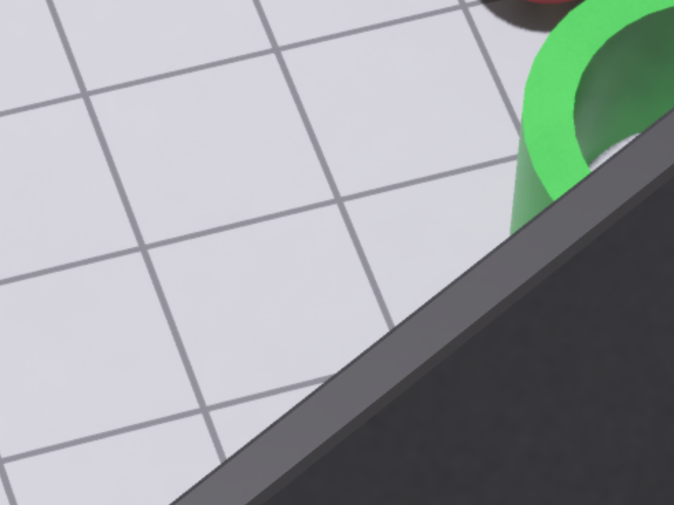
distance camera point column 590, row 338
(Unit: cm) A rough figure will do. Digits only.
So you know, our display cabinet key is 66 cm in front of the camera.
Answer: 57
